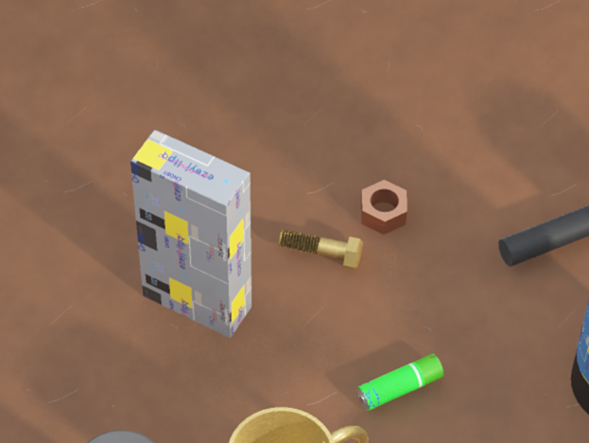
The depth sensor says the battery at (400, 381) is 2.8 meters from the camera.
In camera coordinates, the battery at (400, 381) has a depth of 2.8 meters.
